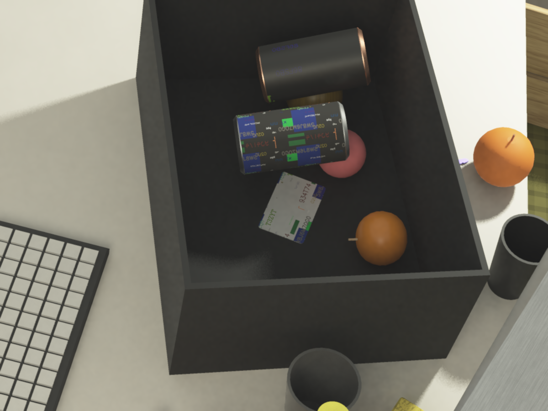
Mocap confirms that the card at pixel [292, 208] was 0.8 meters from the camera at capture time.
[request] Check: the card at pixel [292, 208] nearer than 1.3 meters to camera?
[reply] Yes.
